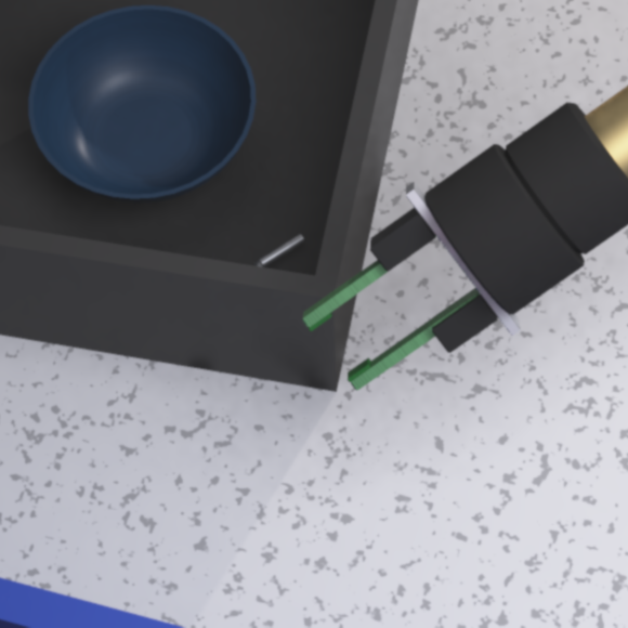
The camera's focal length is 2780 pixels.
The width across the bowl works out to 0.14 m.
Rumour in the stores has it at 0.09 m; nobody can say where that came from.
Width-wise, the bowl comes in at 0.14 m.
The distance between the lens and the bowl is 1.79 m.
